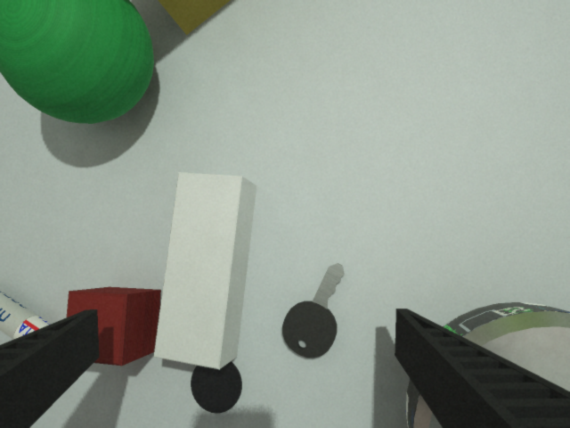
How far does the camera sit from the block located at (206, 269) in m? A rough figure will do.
approx. 0.16 m
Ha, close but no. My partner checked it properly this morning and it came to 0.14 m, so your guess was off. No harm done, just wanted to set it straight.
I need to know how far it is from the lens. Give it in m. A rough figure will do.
0.14 m
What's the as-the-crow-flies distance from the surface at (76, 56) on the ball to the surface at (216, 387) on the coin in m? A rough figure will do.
approx. 0.13 m
